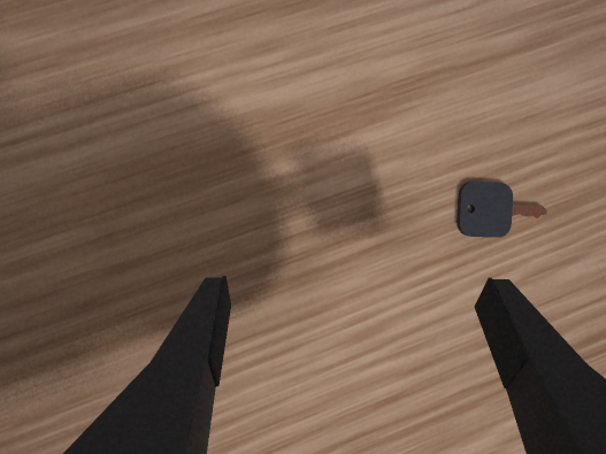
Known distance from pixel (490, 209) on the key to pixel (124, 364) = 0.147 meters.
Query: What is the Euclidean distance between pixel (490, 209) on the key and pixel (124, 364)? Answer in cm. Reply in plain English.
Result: It comes to 14.7 cm.
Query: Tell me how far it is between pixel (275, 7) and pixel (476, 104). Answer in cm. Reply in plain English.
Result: It comes to 8.4 cm.
